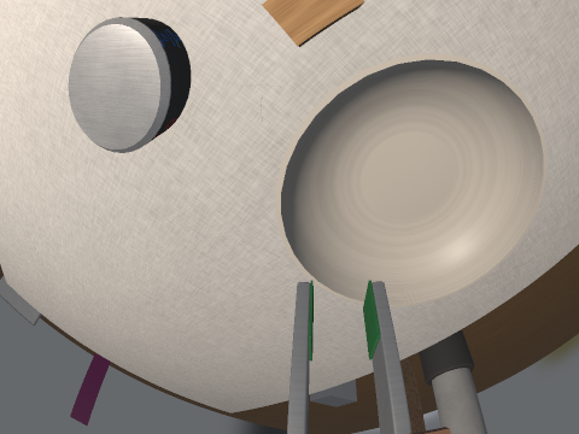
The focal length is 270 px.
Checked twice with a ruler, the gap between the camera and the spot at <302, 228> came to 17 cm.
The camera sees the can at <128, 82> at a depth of 11.9 cm.
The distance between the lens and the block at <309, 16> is 10.6 cm.
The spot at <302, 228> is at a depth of 17 cm.
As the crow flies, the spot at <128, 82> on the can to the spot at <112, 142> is 4 cm.
